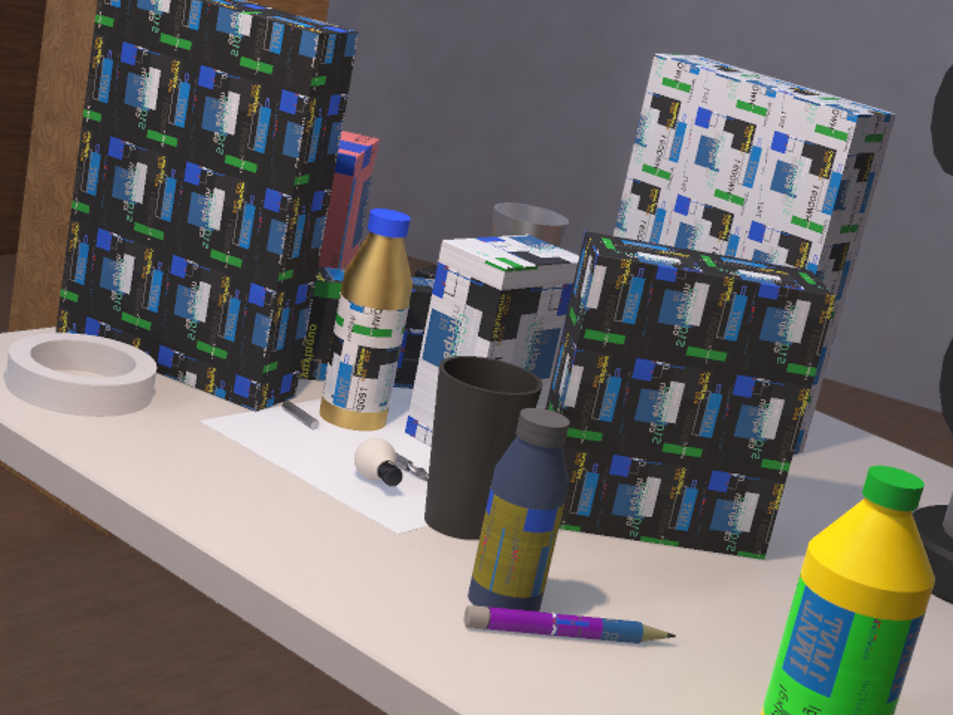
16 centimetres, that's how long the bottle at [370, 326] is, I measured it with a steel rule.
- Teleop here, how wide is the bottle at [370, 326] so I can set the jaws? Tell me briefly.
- 5 centimetres wide.
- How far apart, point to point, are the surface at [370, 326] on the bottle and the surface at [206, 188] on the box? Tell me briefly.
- Straight line: 15 centimetres.
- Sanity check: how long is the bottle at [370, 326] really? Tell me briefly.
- It's 16 centimetres long.
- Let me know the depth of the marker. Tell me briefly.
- That's 97 centimetres.
